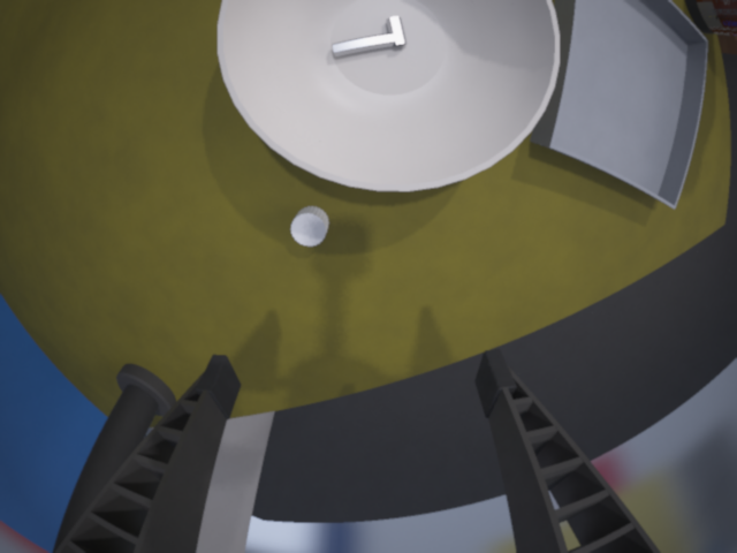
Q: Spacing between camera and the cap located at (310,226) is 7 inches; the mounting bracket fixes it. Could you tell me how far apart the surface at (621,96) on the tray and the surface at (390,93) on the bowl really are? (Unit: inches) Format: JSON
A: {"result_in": 7}
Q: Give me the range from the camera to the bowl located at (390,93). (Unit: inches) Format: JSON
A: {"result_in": 6}
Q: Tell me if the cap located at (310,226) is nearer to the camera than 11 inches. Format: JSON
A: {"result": true}
